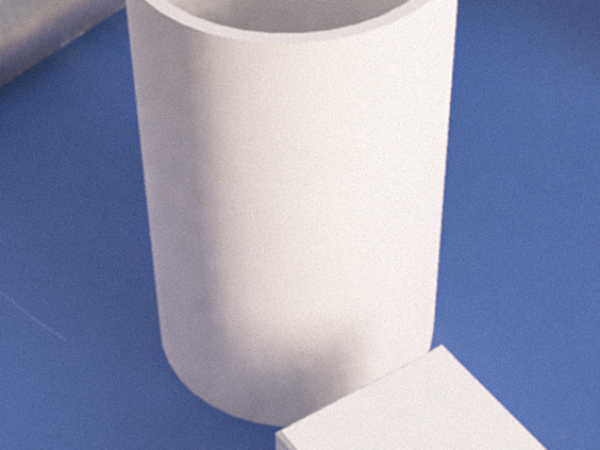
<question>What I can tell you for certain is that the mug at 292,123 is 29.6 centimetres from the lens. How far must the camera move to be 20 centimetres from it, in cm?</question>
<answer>It works out to 9.6 centimetres.</answer>
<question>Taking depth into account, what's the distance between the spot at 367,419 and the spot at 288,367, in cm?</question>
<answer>It comes to 4.1 centimetres.</answer>
